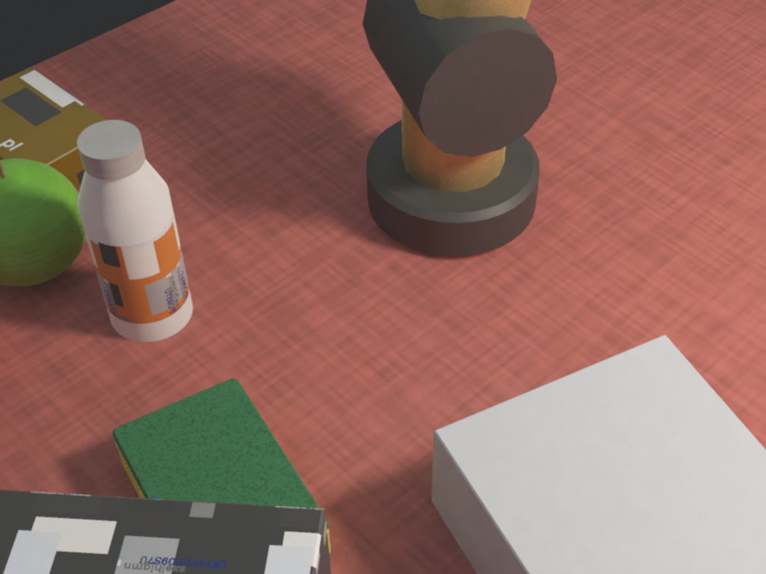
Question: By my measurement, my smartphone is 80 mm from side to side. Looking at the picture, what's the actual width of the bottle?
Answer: around 45 mm

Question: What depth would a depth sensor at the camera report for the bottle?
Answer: around 571 mm

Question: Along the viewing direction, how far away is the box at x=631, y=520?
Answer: around 493 mm

